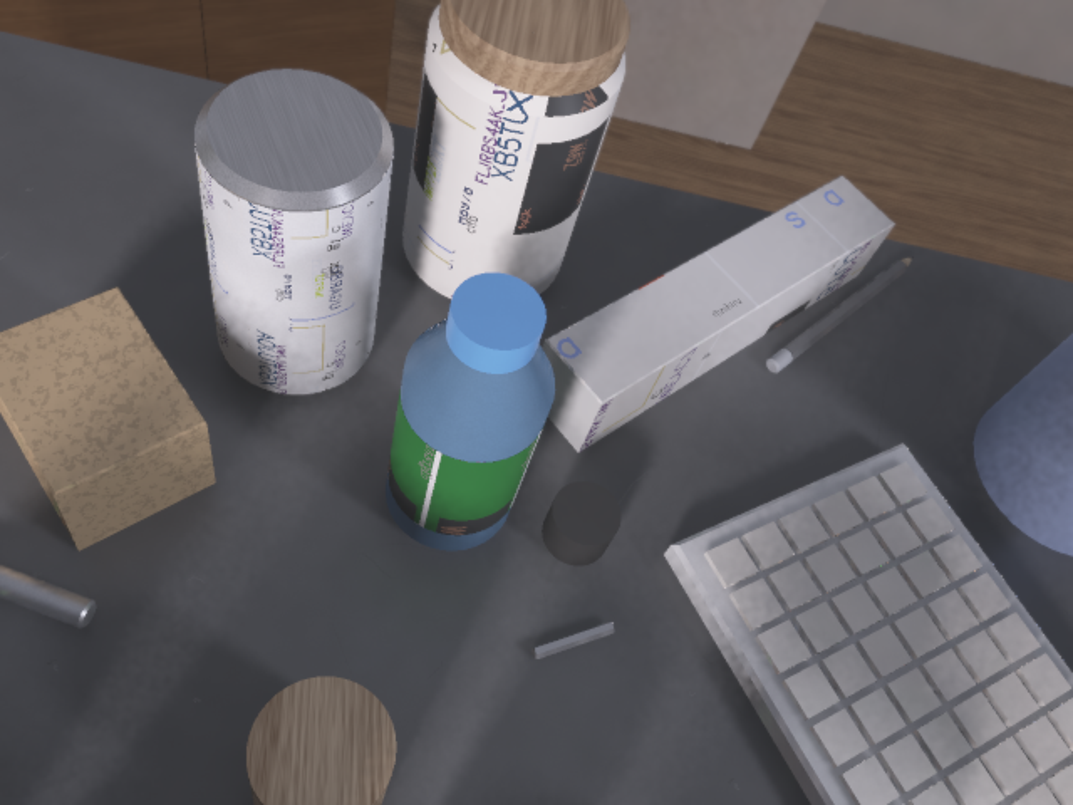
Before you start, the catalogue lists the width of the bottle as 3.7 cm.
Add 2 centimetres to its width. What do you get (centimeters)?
5.7
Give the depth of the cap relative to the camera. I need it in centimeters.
30.1
